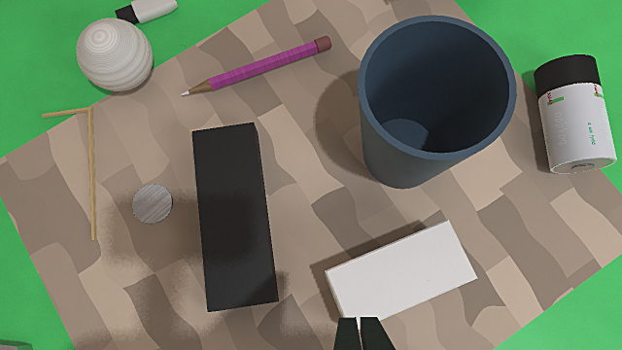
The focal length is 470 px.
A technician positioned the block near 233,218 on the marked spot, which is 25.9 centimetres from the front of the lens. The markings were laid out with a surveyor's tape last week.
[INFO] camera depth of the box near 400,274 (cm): 22.7
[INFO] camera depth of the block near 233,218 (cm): 25.9
